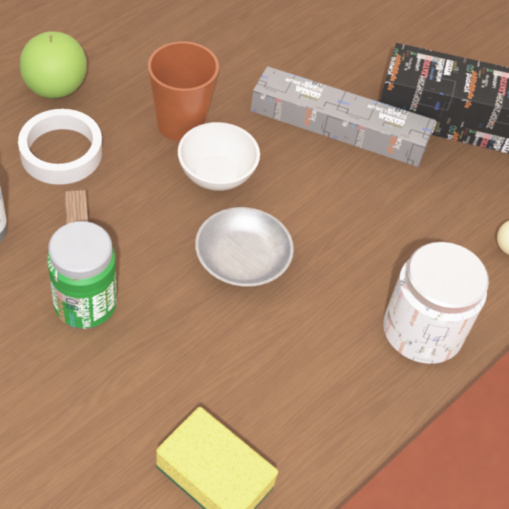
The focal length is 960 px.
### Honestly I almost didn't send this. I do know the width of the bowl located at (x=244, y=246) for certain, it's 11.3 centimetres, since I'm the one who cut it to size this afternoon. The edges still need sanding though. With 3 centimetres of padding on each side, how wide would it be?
17.3 centimetres

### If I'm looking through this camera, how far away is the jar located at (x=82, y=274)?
99 centimetres

